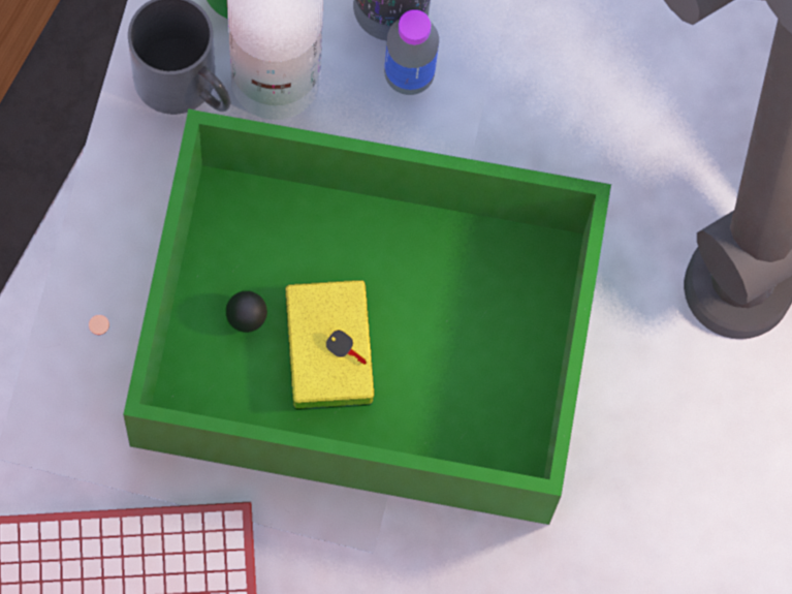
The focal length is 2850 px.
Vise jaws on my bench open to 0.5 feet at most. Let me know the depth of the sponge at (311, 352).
It's about 8.8 feet away.
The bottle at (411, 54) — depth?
The camera is 8.9 feet from the bottle at (411, 54).
